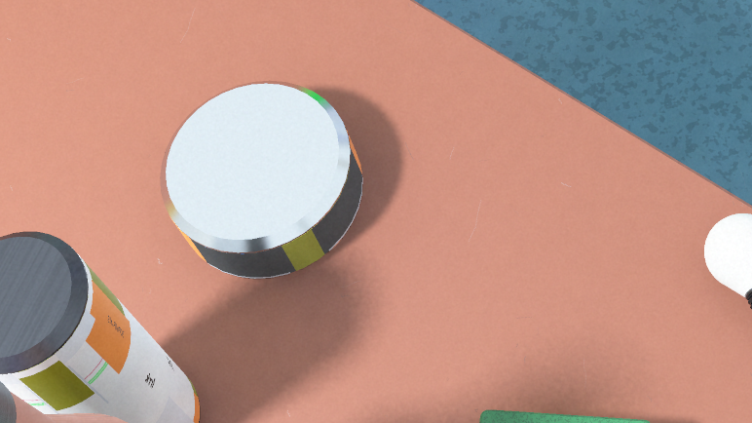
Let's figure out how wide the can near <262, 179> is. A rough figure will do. About 0.08 m.
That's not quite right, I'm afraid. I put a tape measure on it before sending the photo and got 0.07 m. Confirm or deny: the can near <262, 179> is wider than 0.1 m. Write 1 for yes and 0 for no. 0
